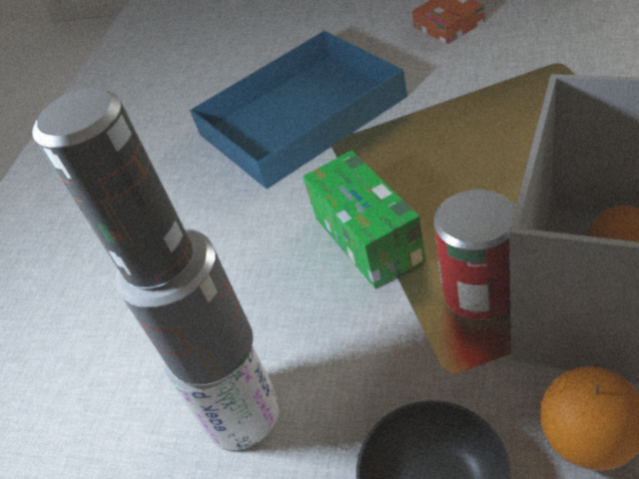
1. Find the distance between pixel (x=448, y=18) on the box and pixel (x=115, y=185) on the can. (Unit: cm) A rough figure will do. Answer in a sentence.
From pixel (x=448, y=18) on the box to pixel (x=115, y=185) on the can it is 72 centimetres.
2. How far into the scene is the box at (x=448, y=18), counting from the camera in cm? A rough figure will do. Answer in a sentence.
Measured from the camera, the box at (x=448, y=18) is 100 centimetres away.
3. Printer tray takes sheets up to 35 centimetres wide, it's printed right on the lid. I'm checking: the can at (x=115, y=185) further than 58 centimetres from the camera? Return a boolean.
false
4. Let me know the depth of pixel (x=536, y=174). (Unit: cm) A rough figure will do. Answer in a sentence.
Seen from the camera, pixel (x=536, y=174) lies at a depth of 58 centimetres.
